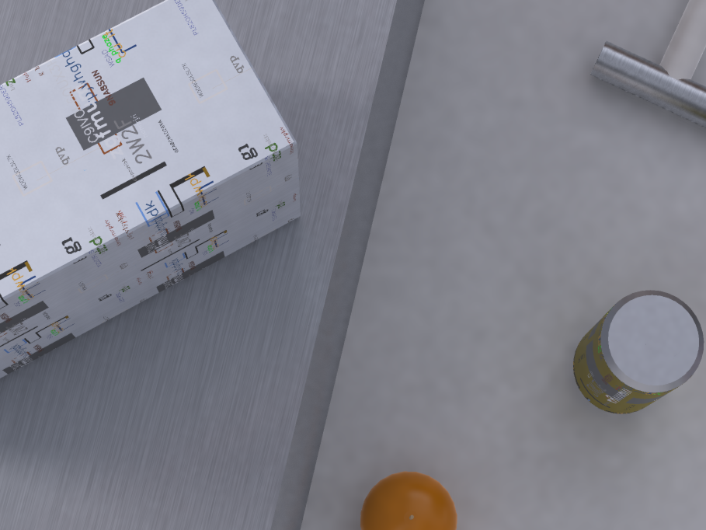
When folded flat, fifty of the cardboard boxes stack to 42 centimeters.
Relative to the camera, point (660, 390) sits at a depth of 101 centimeters.
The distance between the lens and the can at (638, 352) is 102 centimeters.
